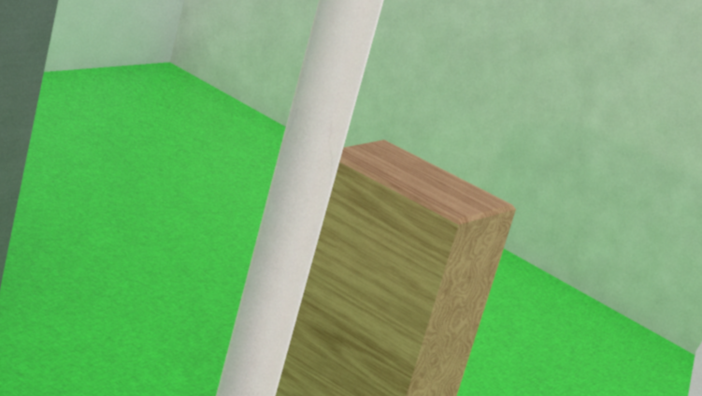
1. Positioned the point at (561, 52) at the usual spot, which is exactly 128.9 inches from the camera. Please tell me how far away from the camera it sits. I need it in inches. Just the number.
128.9
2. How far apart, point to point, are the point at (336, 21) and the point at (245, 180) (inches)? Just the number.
124
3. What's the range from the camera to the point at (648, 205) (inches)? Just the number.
125.6
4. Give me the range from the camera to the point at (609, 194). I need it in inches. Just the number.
127.6
